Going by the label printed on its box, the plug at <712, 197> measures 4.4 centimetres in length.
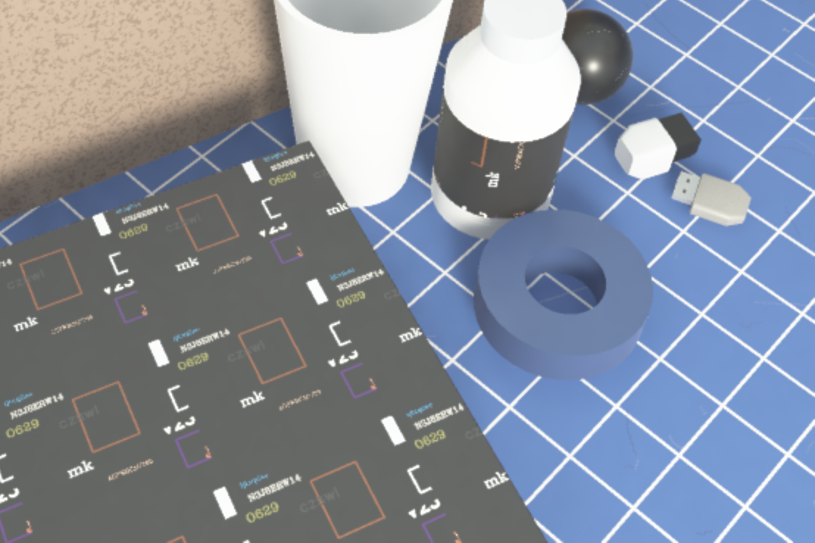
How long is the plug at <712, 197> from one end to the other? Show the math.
Actual size: about 4.4 cm (as stated)
There's nothing to calculate: the length is 4.4 cm.
